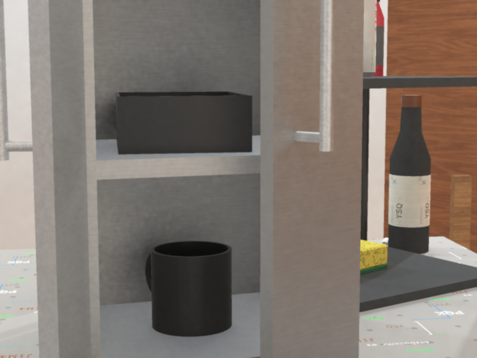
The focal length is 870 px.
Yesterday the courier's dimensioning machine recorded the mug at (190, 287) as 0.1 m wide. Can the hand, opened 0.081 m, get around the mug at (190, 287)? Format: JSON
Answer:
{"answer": false}
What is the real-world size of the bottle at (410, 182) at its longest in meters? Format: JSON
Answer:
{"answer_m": 0.28}
